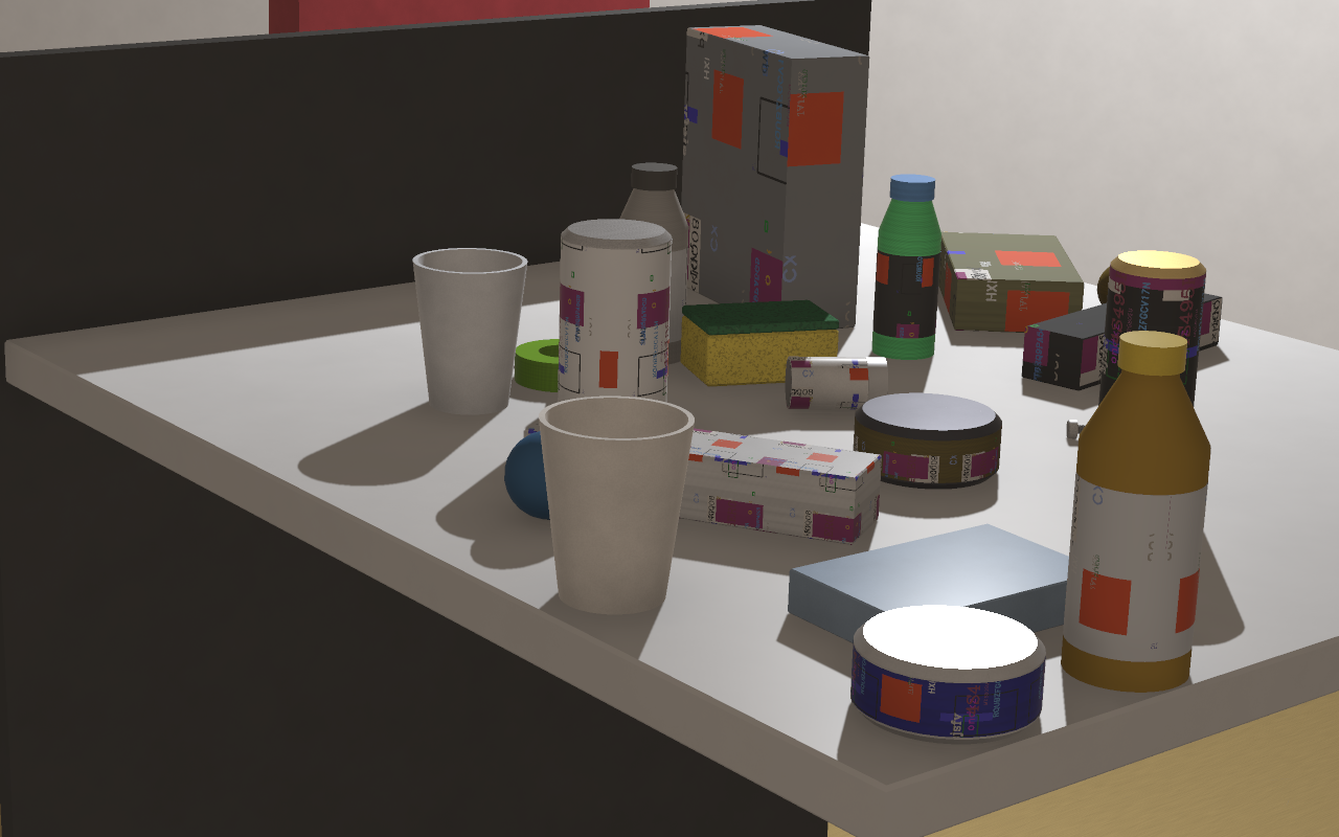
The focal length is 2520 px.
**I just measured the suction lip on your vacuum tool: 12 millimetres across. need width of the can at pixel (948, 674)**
83 millimetres.

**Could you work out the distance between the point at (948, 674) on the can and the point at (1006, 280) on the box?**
737 millimetres.

